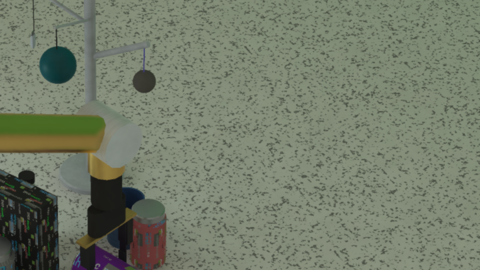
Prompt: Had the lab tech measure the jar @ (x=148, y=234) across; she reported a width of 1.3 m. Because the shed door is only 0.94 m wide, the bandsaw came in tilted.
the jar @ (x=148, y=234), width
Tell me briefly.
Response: 1.3 m can't be right. It looks like about 0.06 m.

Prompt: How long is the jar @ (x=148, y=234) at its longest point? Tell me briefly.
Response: I make the jar @ (x=148, y=234) about 0.13 m.

